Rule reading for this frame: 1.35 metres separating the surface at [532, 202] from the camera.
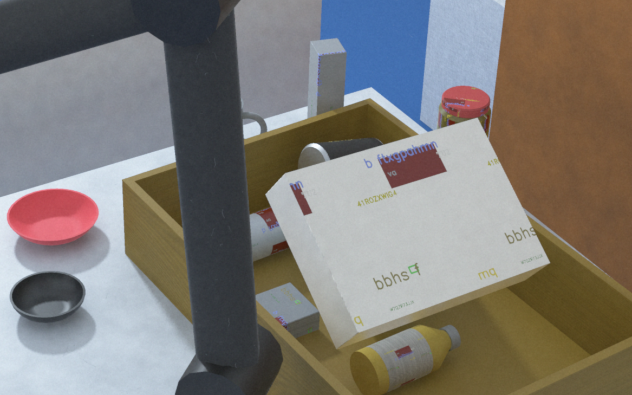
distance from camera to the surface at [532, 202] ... 1.35 metres.
